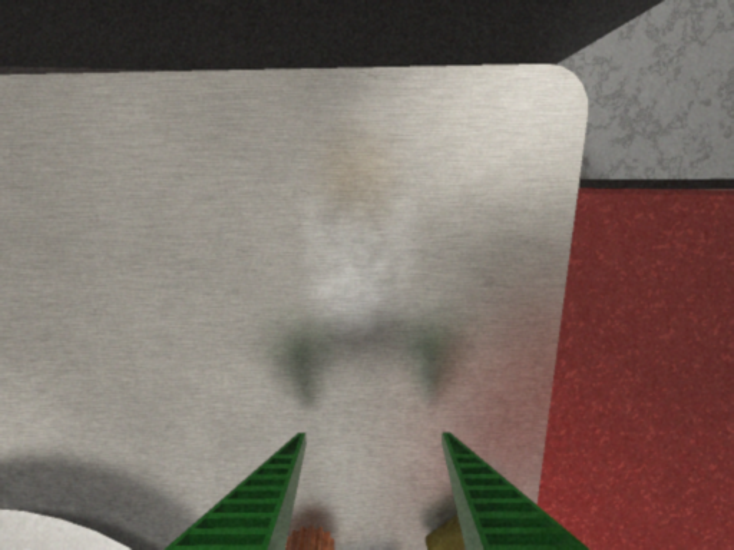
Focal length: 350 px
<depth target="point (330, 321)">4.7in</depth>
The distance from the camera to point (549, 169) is 4.2in.
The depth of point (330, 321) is 4.7in.
